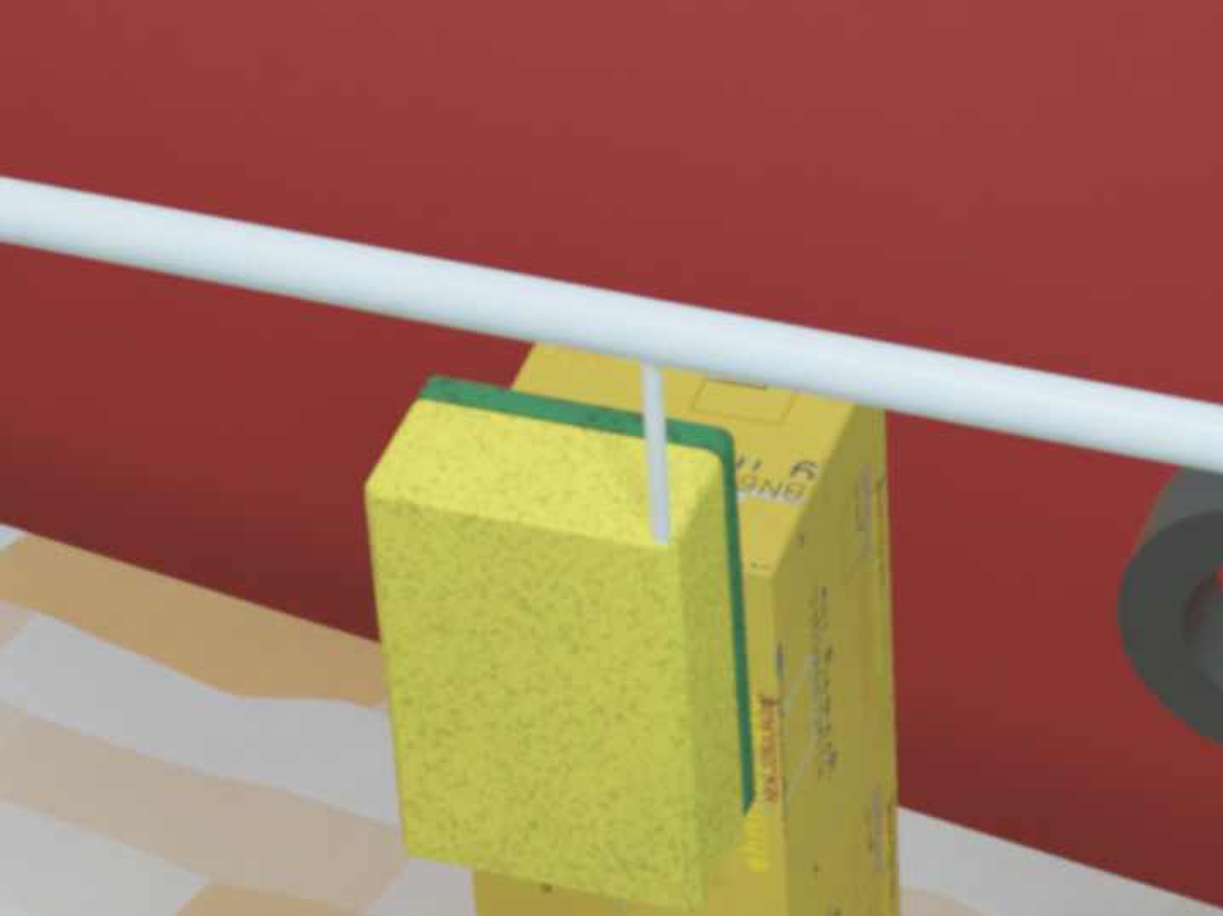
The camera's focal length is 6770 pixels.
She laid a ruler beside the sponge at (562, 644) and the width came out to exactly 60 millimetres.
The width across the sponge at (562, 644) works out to 60 millimetres.
